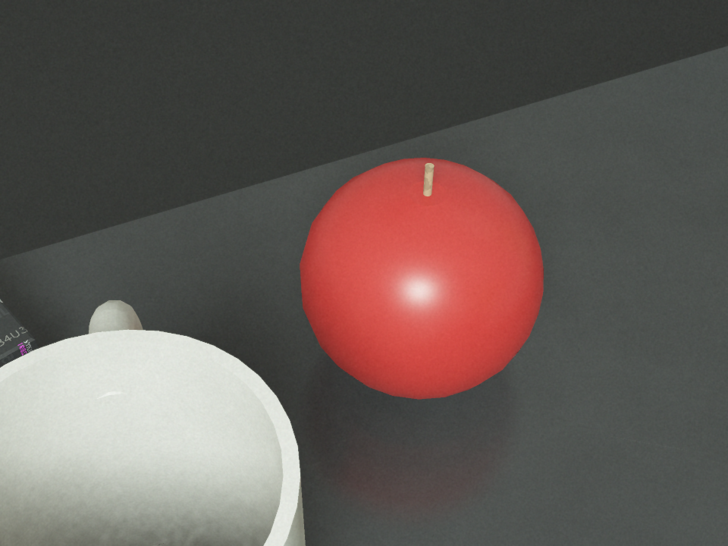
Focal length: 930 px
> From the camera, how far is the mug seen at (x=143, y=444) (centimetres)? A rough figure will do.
21 cm
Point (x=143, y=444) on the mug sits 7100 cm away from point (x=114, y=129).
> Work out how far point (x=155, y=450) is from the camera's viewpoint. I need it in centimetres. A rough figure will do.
21 cm
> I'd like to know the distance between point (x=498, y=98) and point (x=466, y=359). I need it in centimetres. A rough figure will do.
144 cm
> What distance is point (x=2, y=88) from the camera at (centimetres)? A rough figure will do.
166 cm
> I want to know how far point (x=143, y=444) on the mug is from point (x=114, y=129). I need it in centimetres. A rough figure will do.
7100 cm can't be right. It looks like about 145 cm.
